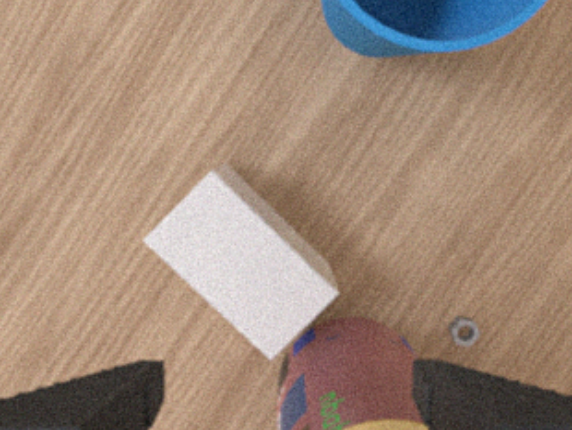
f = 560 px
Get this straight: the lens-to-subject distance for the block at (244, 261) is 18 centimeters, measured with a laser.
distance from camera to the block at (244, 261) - 18 centimeters.
